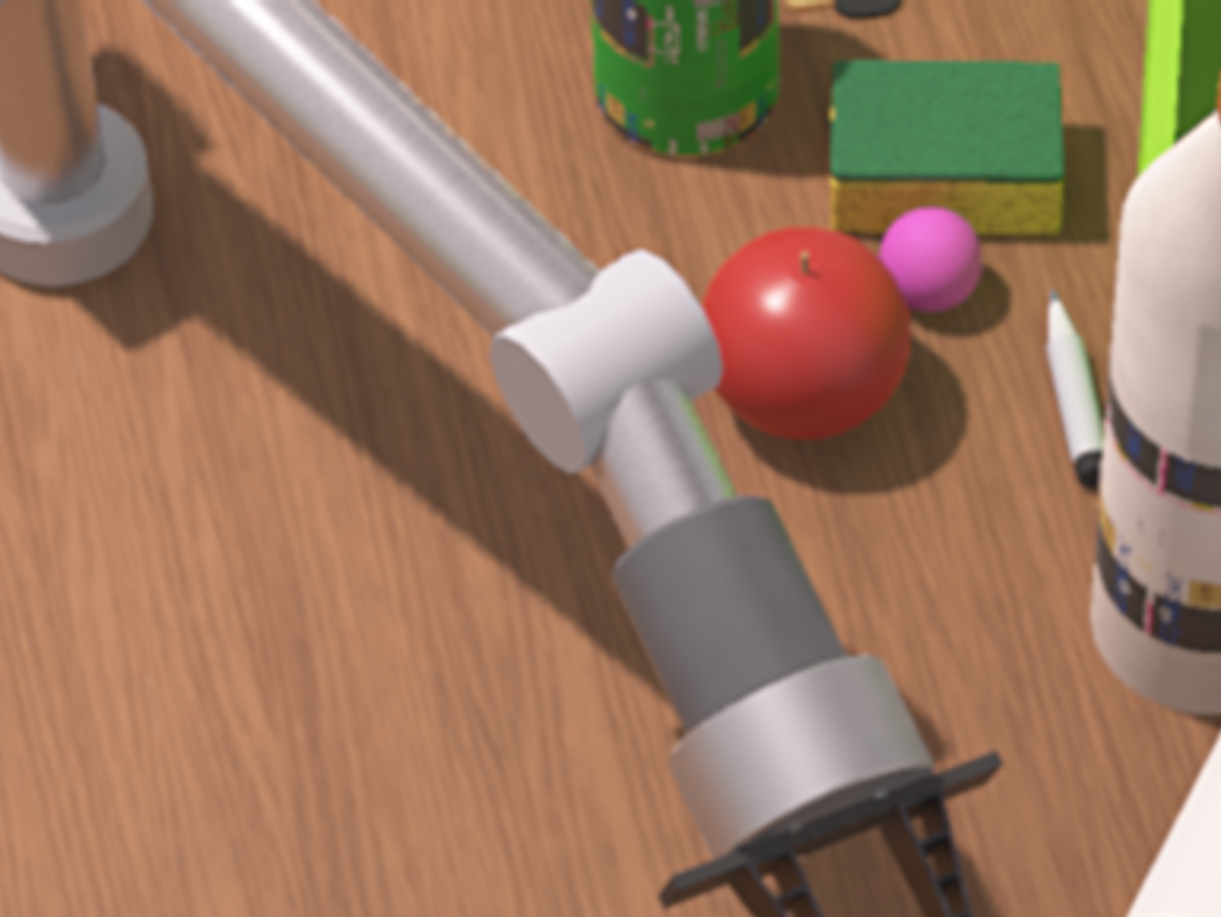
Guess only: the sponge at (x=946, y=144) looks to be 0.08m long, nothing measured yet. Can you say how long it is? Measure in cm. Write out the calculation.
Depth ≈ 224.0 cm
Endpoints: (832, 147), (1060, 147)
Size in pixels = 1060 - 832 = 228 px
Focal length ≈ 5730 px
Real size = depth × size in pixels / focal length = 224.0 × 228 / 5730 = 8.9 cm
